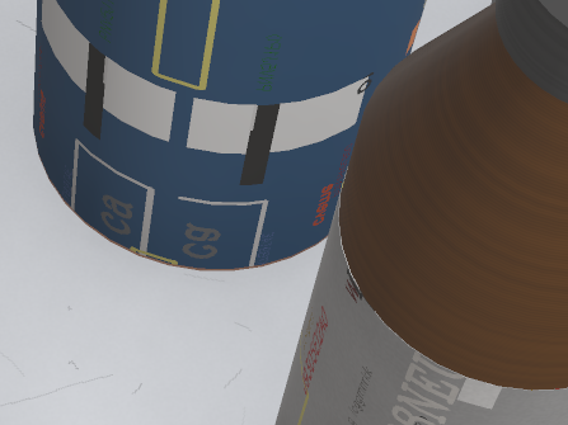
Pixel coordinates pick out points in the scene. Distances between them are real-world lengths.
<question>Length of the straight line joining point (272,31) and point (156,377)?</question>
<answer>approximately 8.8 centimetres</answer>
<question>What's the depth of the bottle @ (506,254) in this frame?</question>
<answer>approximately 26 centimetres</answer>
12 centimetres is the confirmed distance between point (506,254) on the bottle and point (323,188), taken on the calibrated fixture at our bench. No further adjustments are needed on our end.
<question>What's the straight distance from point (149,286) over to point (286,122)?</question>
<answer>approximately 6.1 centimetres</answer>
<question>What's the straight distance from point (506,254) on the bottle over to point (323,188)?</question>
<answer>12 centimetres</answer>
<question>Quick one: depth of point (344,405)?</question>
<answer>approximately 31 centimetres</answer>
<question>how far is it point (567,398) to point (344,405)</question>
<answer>approximately 4.1 centimetres</answer>
